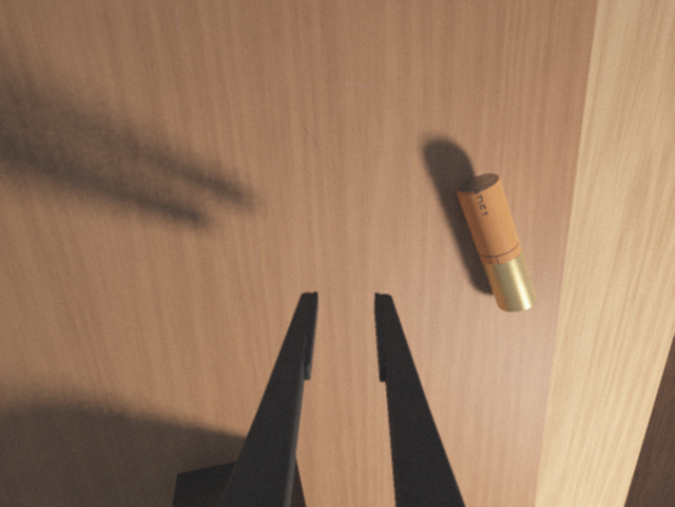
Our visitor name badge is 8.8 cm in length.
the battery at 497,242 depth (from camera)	17.5 cm
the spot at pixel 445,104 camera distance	16.9 cm
